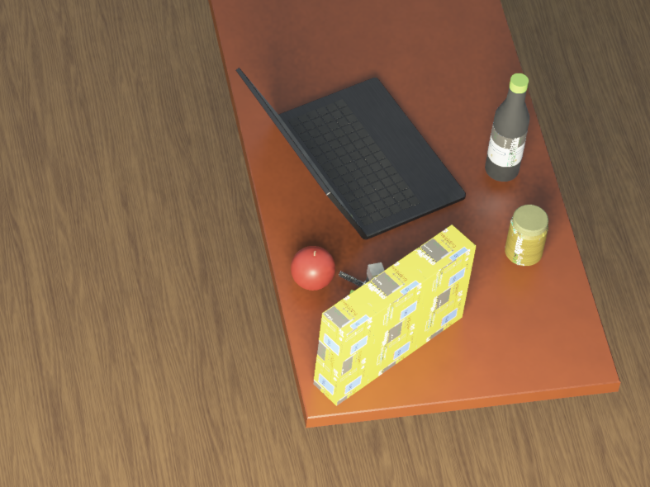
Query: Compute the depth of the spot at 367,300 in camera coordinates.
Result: ~14.5 ft
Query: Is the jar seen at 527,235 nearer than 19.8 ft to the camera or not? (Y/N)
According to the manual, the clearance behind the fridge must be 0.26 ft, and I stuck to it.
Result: Y
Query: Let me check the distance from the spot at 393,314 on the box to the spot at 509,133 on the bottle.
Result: ~1.5 ft
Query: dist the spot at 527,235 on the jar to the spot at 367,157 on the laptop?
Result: ~1.1 ft
